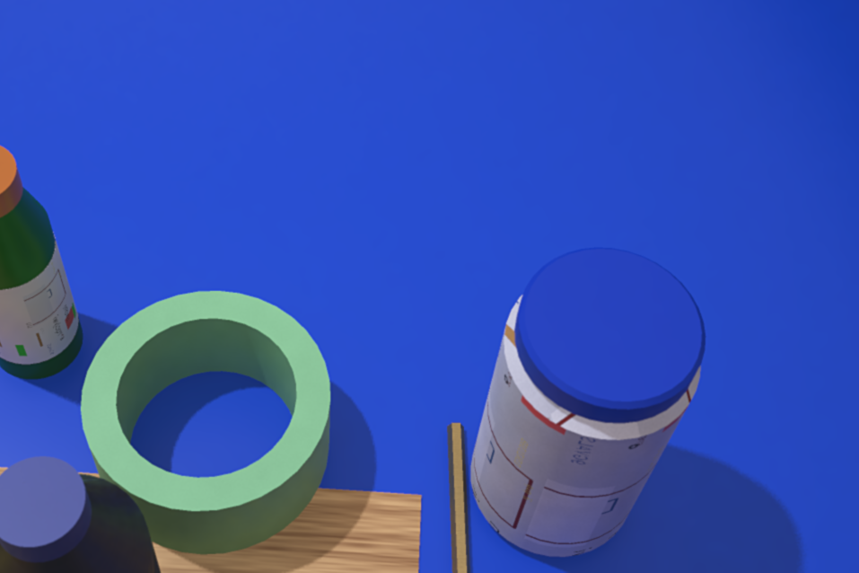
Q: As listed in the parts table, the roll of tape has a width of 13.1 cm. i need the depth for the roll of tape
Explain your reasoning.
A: Actual size = 13.1 cm (your figure)
Opposite edges: (94, 460), (329, 382)
Apparent size = √((329 − 94)² + (460 − 382)²) = 248 px
Focal length ≈ 1220 px
Depth = focal length × actual size ÷ apparent size = 1220 × 13.1 ÷ 248 = 64.4 cm
